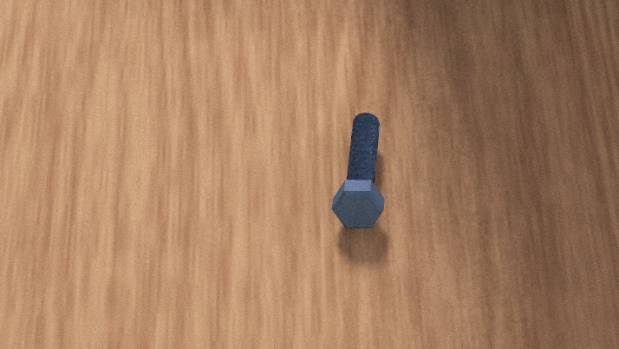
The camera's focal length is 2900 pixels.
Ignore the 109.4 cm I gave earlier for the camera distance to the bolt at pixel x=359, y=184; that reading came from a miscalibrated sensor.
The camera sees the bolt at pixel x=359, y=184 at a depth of 49.9 cm.
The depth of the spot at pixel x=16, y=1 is 57 cm.
